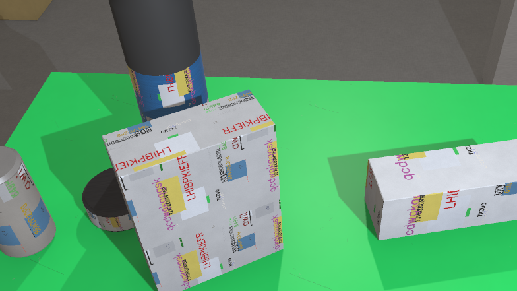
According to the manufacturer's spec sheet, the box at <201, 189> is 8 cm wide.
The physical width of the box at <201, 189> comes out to 8 cm.
